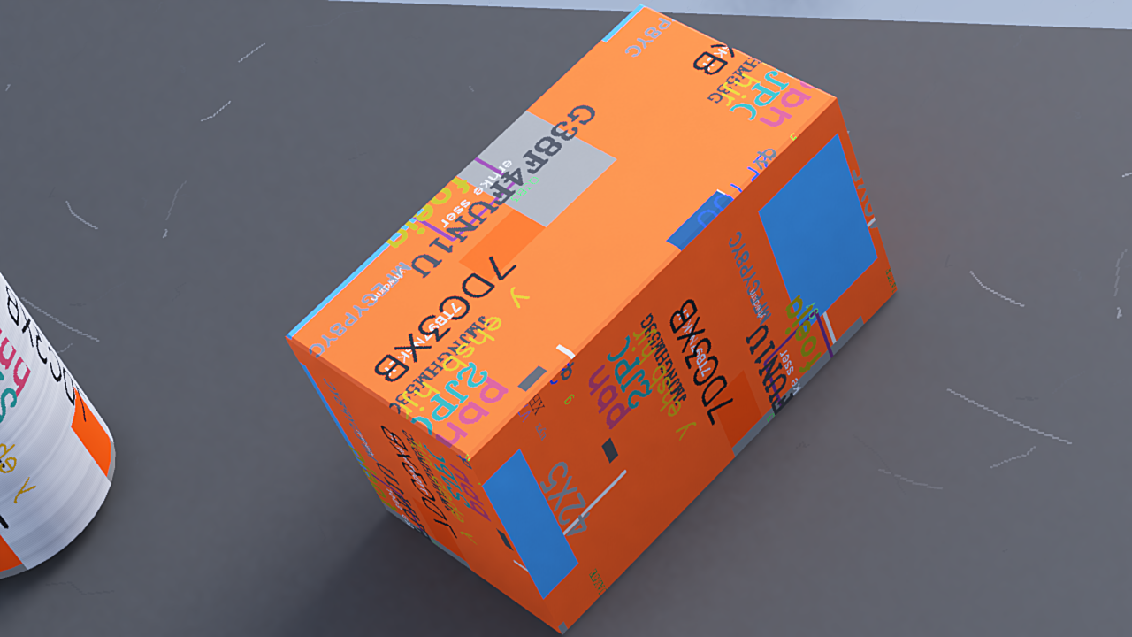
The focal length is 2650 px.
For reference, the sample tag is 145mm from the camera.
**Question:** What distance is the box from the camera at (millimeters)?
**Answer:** 598 mm

